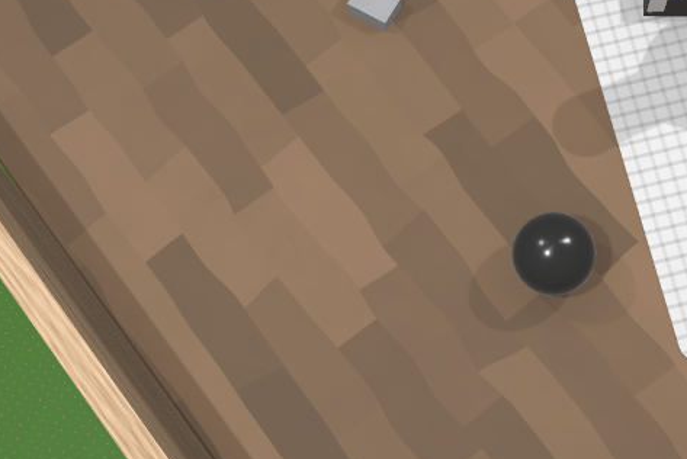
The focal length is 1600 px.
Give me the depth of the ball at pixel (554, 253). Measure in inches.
45.9 in

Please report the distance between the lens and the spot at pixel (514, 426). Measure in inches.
47 in

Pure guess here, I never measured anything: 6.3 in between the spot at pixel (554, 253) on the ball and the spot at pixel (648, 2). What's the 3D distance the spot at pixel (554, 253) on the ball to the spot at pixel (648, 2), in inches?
9.2 in

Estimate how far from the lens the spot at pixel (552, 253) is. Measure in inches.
45.9 in

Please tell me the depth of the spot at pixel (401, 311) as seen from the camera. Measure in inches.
48.2 in

